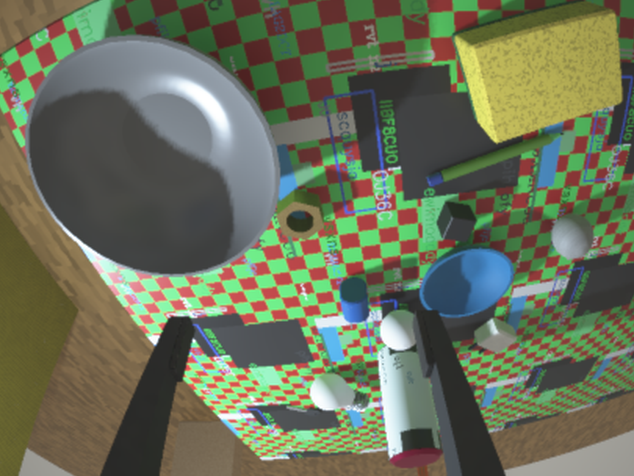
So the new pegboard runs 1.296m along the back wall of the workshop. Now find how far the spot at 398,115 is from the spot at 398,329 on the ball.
0.198m.

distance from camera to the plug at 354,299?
0.332m.

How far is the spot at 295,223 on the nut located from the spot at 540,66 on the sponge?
0.206m.

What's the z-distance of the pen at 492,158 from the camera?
0.265m.

